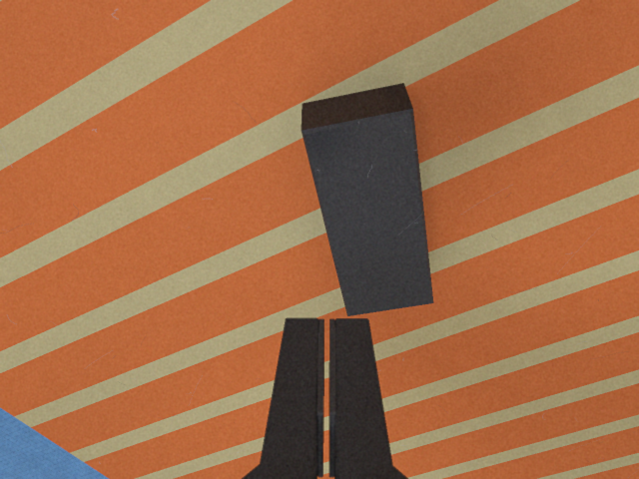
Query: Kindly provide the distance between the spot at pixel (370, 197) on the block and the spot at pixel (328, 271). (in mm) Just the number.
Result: 53
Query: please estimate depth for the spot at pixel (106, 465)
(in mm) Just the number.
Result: 290
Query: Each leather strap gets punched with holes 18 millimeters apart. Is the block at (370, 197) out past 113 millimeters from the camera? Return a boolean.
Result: true
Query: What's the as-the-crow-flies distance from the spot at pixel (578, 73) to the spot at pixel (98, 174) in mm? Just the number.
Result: 155
